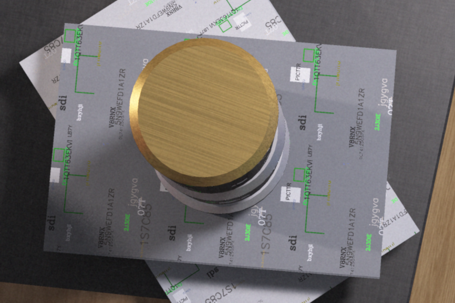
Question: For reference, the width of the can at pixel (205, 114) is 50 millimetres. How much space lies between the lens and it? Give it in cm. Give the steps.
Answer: Real size = 5.0 cm, as given
Edge pixels: (131, 95), (275, 133)
Size in pixels = √((275 − 131)² + (133 − 95)²) = 149 px
Focal length ≈ 1410 px
Depth = focal length × real size ÷ size in pixels = 1410 × 5.0 ÷ 149 = 47.3 cm
